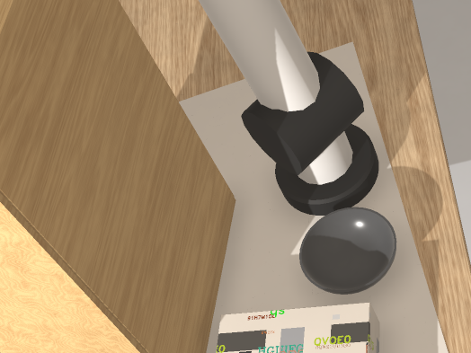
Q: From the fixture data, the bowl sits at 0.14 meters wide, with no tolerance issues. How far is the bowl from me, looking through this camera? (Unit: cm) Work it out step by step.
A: Actual span = 14.0 cm (your figure)
Edges: (299, 251), (395, 251)
Apparent span = 395 - 299 = 96 px
Focal length: about 1010 px
Distance = focal length * actual span / apparent span = 1010 * 14.0 / 96 = 147.3 cm
